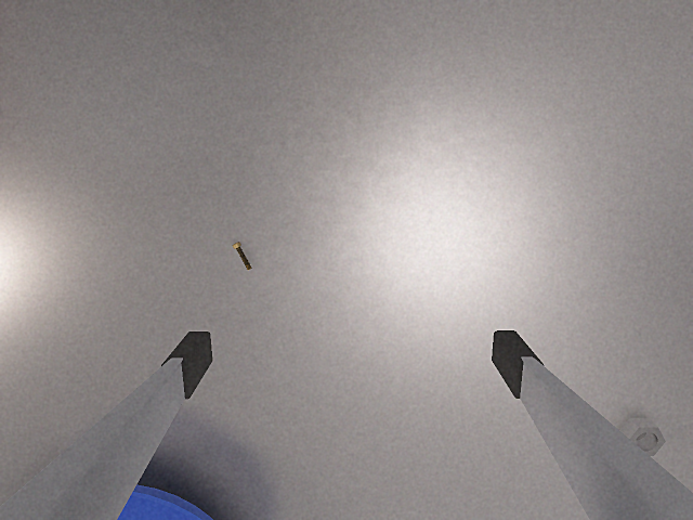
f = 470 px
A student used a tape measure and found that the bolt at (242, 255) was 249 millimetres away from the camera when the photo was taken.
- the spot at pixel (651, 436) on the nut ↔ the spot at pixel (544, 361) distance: 78 millimetres
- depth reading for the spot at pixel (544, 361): 265 millimetres
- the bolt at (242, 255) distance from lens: 249 millimetres
